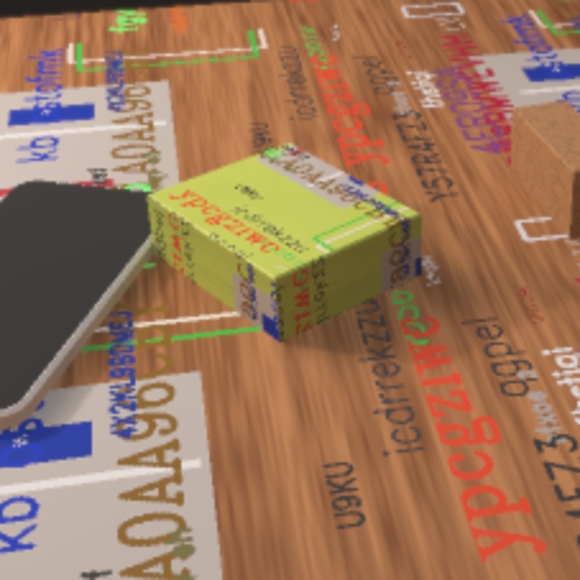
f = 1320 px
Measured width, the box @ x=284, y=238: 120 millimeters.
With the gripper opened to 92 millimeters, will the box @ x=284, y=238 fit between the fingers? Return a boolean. False
